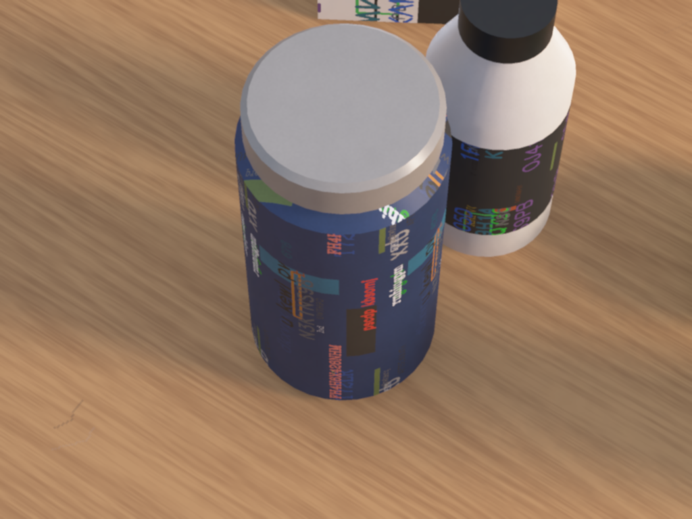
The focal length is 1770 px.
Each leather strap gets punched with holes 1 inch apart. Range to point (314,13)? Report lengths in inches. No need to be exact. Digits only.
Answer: 27
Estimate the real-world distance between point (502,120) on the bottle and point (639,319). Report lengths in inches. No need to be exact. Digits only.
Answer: 4
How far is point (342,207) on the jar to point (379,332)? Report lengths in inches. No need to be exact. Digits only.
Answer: 3
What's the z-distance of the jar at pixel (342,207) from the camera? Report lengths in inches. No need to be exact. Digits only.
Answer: 19
